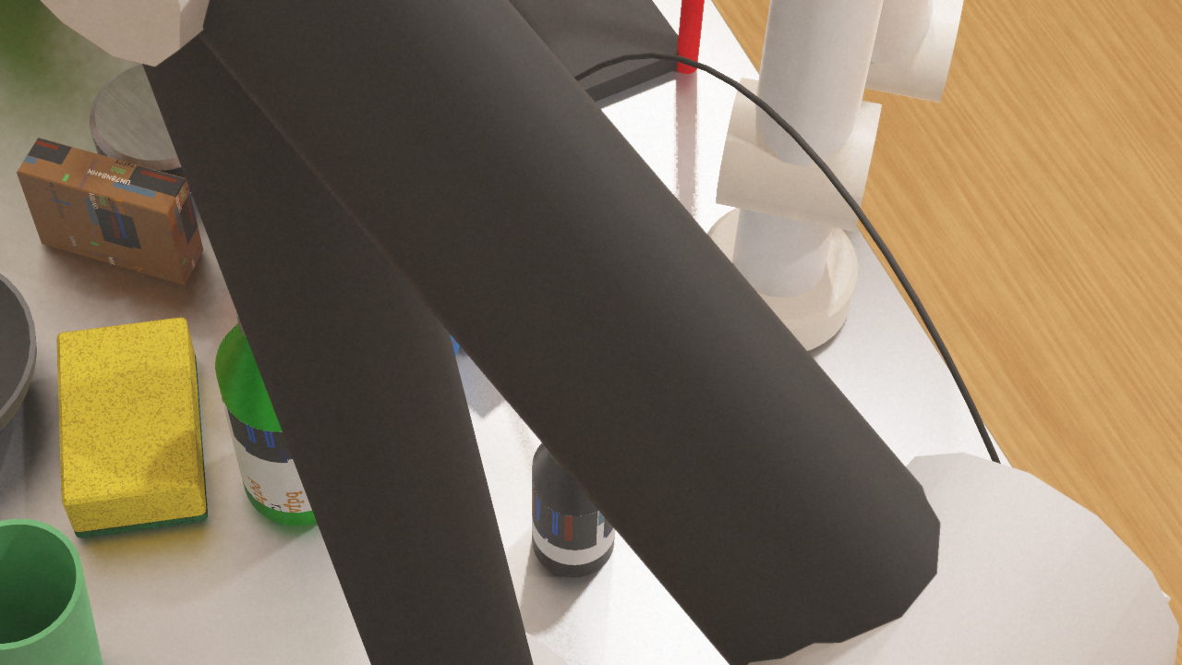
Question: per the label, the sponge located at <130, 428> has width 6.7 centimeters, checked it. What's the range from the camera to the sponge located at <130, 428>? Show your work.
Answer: True span ≈ 6.7 cm (from the question)
Edges: (59, 433), (201, 422)
Apparent span = √((201 - 59)² + (433 - 422)²) = 142 px
Focal length ≈ 1980 px
Distance = focal length · true span / apparent span = 1980 · 6.7 / 142 = 93.4 cm
